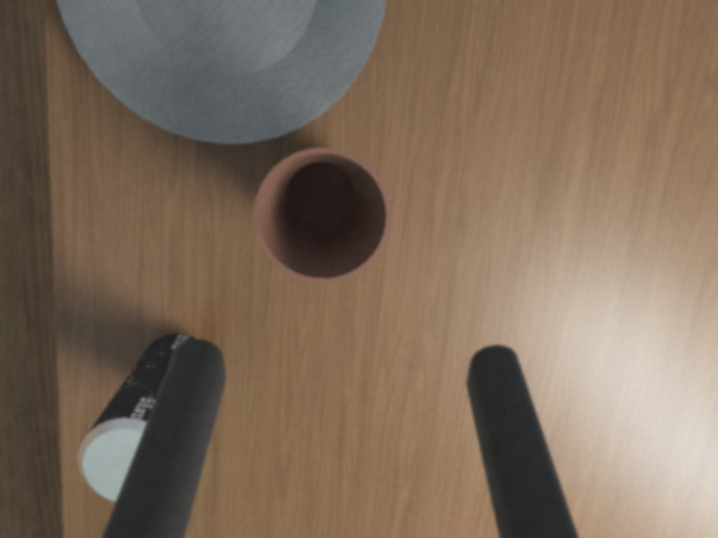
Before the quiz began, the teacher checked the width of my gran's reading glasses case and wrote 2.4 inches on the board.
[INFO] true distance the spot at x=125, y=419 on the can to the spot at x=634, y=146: 15.3 inches
